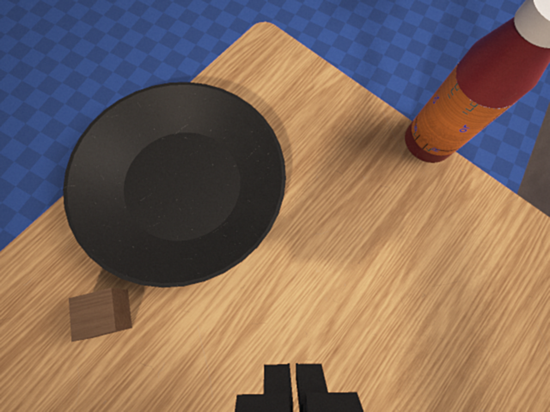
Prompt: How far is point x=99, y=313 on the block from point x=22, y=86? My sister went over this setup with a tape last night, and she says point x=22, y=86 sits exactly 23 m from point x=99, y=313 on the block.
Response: It looks closer to 22.8 cm, so I'd double-check that 23 m.

